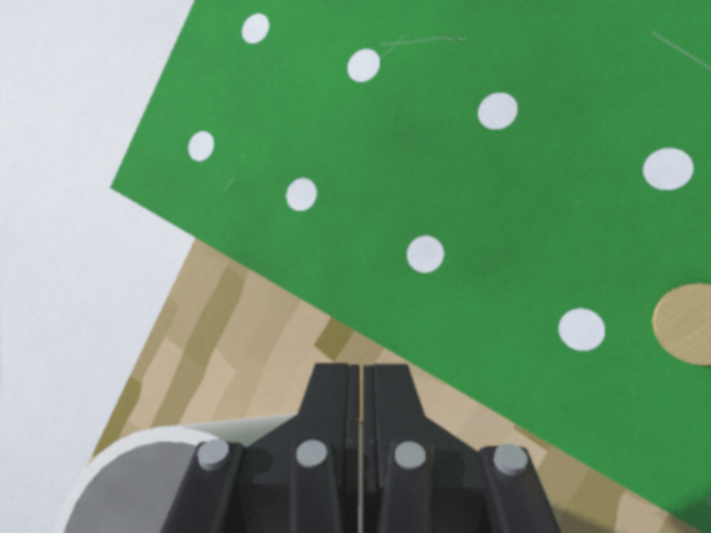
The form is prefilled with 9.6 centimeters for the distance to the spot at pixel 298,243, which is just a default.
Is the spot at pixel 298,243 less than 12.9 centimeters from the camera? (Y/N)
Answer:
N.
